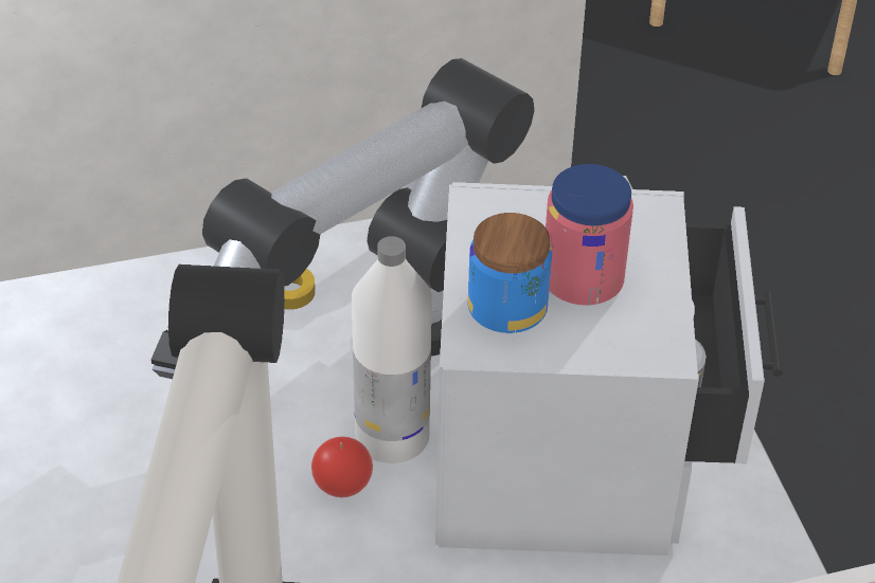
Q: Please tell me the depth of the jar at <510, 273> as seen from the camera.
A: roughly 1.8 meters
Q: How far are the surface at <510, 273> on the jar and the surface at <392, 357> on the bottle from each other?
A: roughly 0.24 meters
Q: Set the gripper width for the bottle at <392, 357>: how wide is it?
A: roughly 0.09 meters
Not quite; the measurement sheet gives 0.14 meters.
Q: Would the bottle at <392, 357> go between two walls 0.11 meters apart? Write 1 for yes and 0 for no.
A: 0
